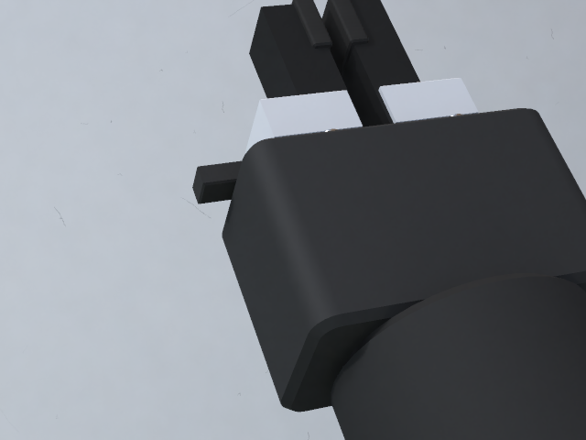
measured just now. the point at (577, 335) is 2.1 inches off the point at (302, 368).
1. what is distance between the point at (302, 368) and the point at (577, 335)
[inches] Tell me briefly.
According to the information above, 2.1 inches.
